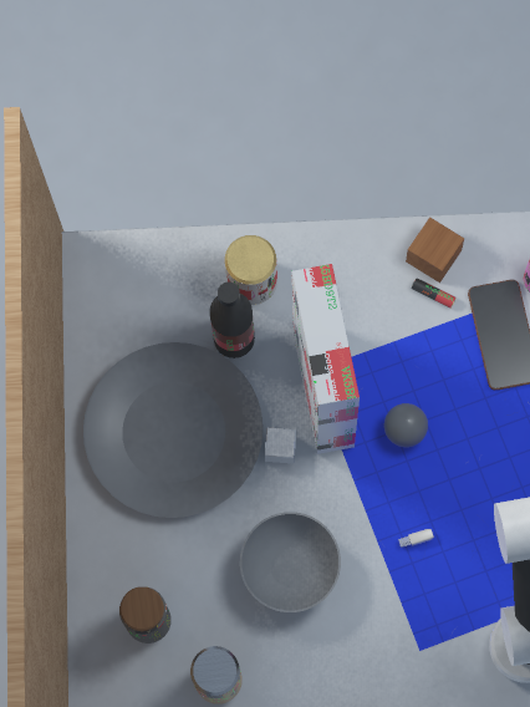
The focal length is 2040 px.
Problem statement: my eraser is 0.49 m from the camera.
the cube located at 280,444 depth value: 2.89 m.
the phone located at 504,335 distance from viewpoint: 2.96 m.
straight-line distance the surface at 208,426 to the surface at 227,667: 0.38 m.
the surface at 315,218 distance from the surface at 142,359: 0.91 m.
